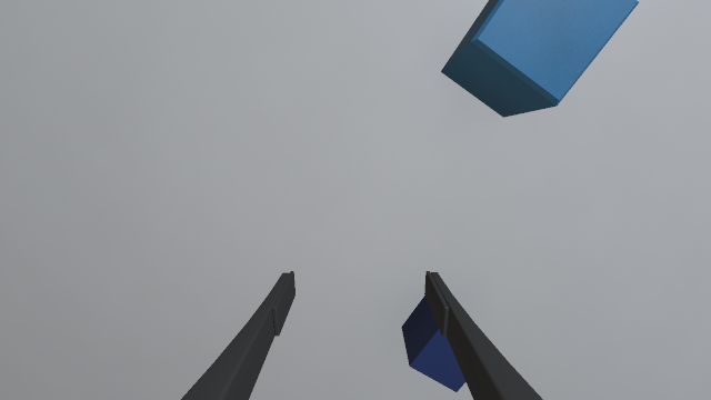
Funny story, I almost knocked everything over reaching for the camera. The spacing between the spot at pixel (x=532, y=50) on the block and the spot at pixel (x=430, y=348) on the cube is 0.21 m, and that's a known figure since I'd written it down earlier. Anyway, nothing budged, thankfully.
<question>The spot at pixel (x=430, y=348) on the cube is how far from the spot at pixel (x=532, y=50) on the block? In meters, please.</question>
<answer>From what you told me, 0.21 m.</answer>
